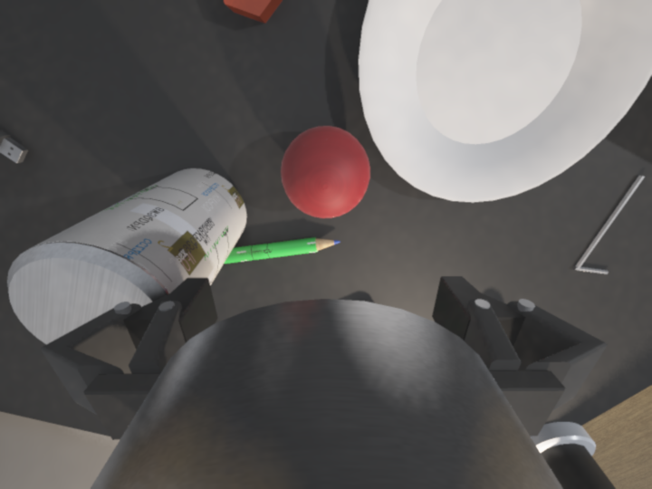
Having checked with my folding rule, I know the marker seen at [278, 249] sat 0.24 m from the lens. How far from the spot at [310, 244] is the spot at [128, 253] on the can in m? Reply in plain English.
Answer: A string stretched from the spot at [128, 253] on the can to the spot at [310, 244] would measure 0.143 m.
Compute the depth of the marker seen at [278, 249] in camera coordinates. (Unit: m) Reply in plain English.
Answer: The camera is separated from the marker seen at [278, 249] by 0.24 m.
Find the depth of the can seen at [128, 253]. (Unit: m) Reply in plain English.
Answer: The distance from the camera to the can seen at [128, 253] is 0.112 m.
